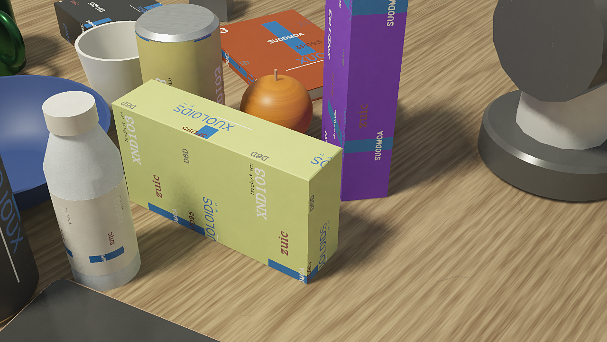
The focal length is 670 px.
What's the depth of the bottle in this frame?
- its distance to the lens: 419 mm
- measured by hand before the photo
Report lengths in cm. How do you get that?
Distance from the camera = 41.9 cm (your figure)
No estimate is needed, so the answer is 41.9 cm.
